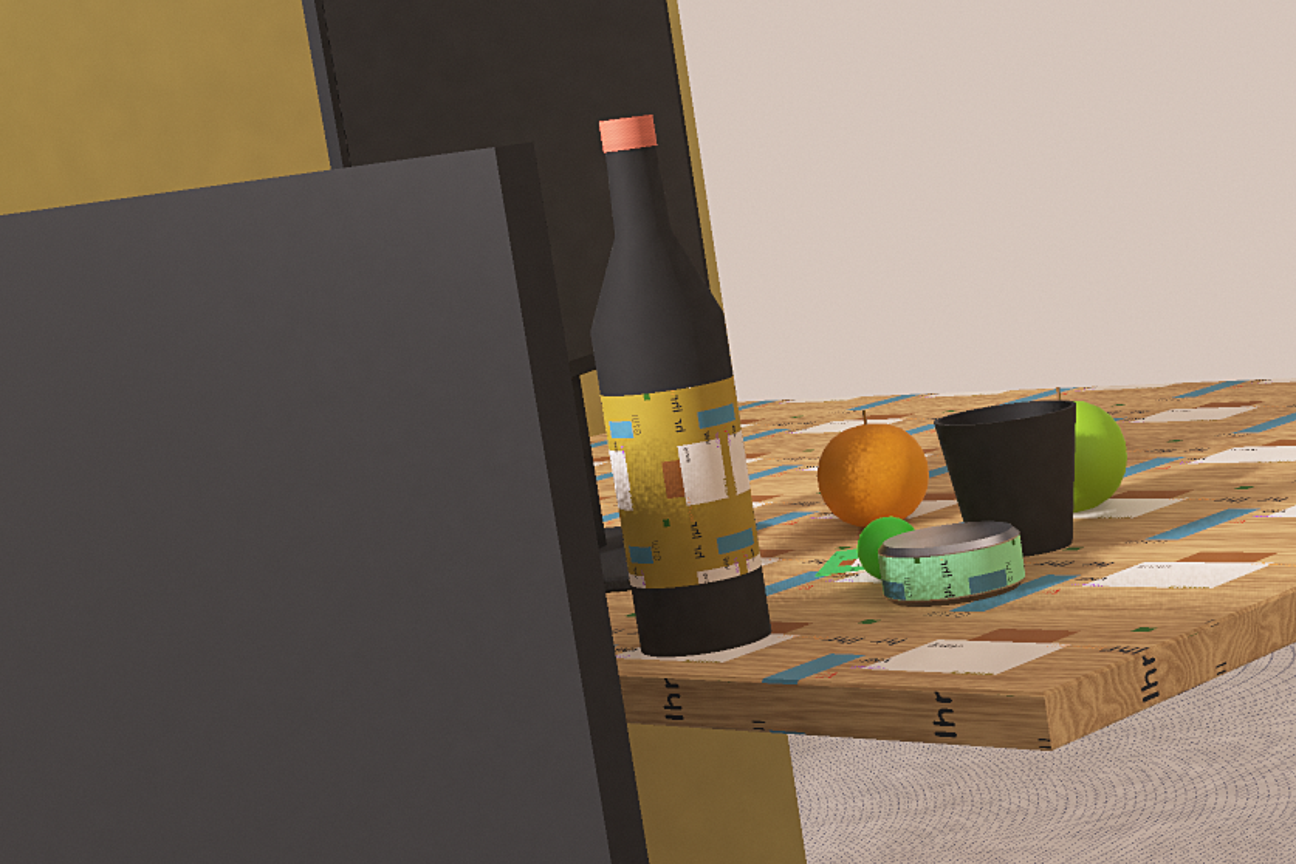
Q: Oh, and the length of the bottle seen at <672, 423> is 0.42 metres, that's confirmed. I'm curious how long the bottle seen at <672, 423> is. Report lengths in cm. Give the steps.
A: Physical span ≈ 42.0 cm (your figure)
No estimate is needed, so the answer is 42.0 cm.
